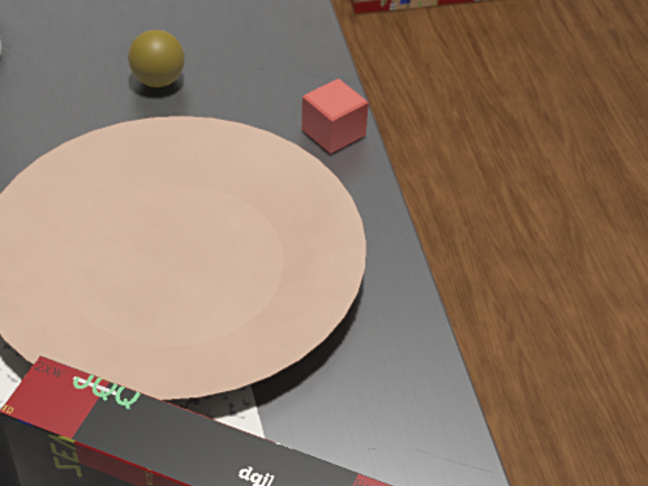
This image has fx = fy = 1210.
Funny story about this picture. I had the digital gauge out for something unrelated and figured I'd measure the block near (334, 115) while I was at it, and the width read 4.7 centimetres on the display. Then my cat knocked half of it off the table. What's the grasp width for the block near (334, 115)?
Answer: 4.7 centimetres
